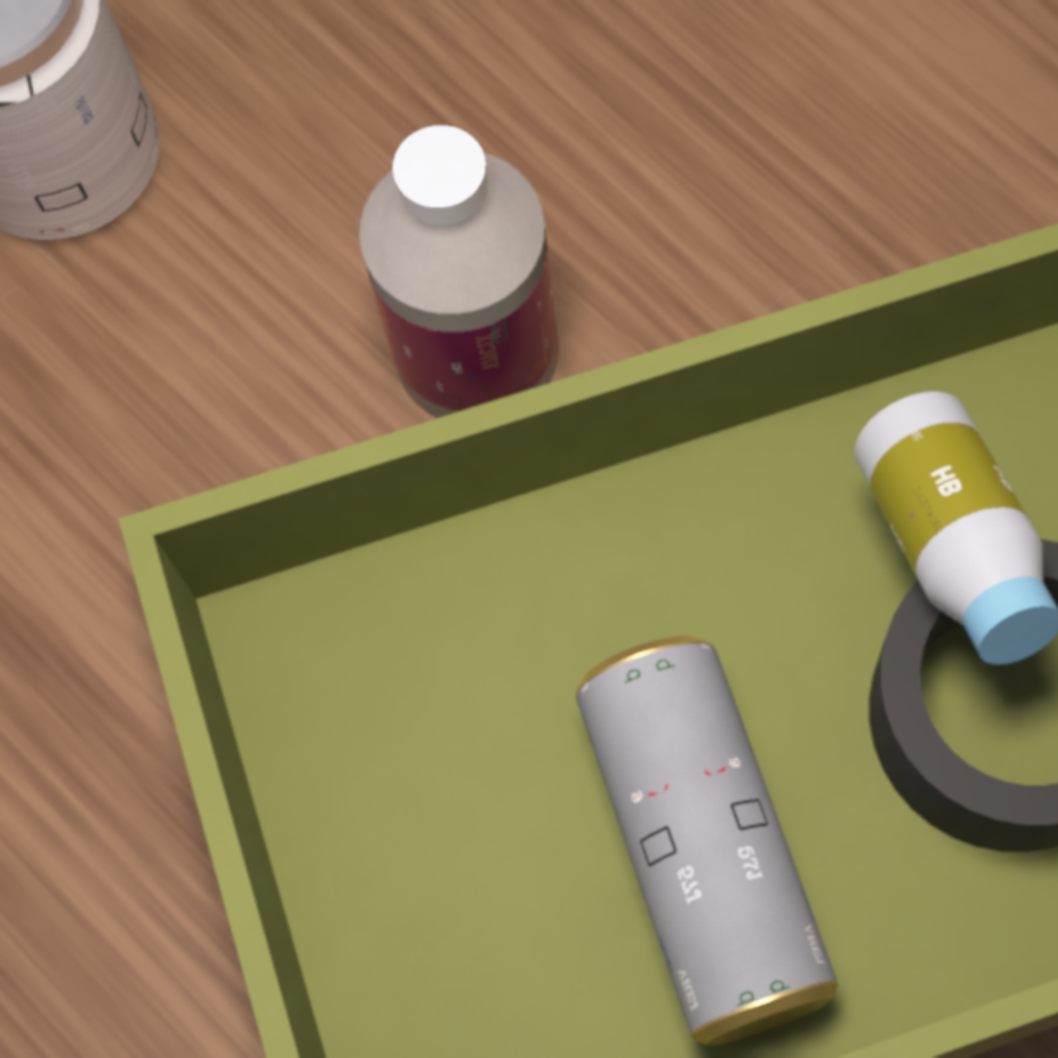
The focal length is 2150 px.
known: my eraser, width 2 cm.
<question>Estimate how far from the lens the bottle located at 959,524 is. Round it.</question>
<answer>72 cm.</answer>
